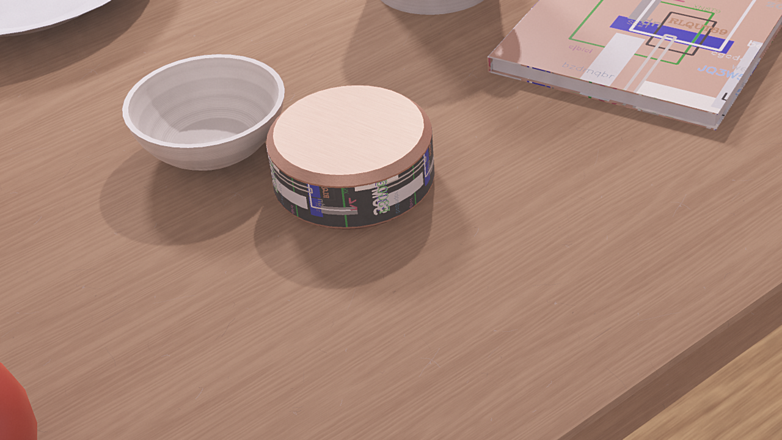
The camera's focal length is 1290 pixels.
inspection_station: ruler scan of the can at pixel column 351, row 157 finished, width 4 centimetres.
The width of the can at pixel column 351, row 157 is 4 centimetres.
